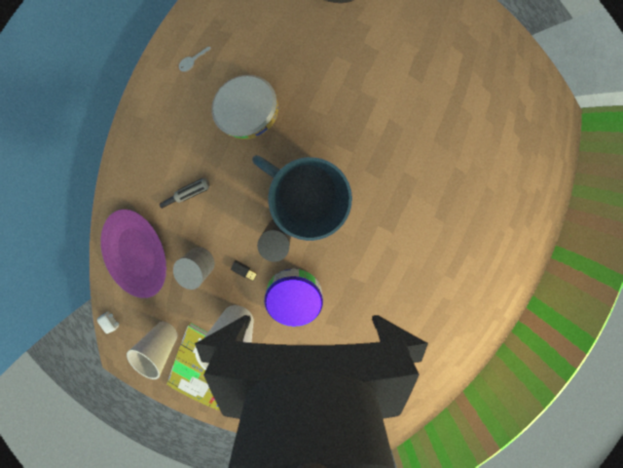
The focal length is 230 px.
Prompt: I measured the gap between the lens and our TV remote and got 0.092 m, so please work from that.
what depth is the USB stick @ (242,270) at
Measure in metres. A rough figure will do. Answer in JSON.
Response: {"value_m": 0.32}

